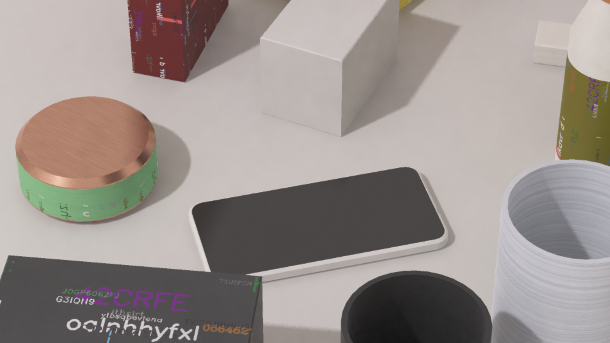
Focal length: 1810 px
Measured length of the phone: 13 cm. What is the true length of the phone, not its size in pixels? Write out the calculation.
Physical size = 13.0 cm (from the question)
So the length is 13.0 cm.
